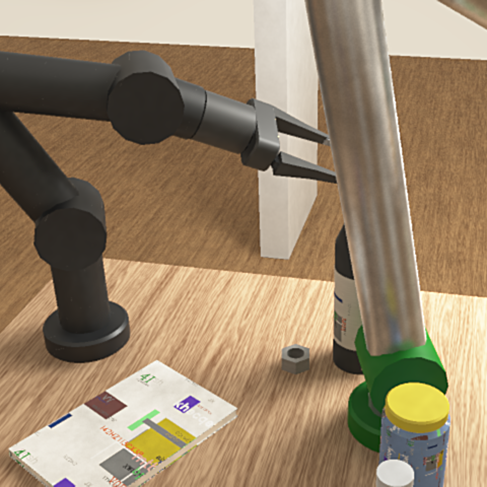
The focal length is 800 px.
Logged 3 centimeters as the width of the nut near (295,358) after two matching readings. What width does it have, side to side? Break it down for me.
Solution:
True span = 3.0 cm (from the question)
So the width is 3.0 cm.
